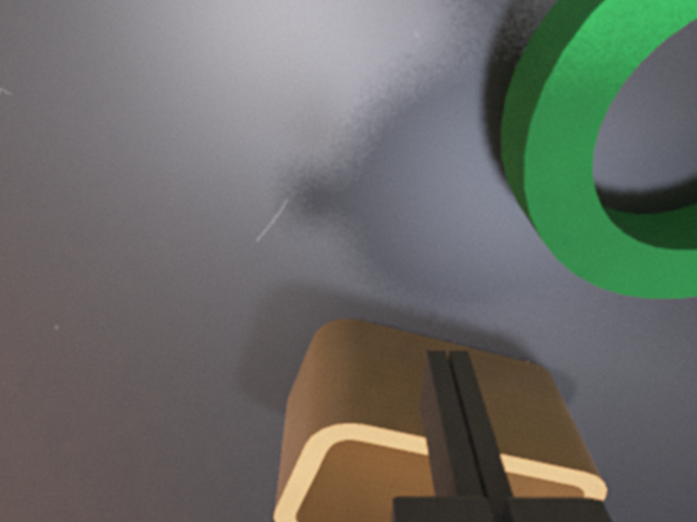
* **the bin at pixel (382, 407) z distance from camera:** 17 centimeters.
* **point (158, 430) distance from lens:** 24 centimeters.
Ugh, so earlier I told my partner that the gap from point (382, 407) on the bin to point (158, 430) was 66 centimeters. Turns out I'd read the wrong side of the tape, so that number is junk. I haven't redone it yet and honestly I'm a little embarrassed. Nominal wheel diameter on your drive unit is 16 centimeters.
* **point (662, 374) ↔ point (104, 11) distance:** 26 centimeters.
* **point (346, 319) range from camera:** 21 centimeters.
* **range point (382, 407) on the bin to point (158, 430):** 13 centimeters.
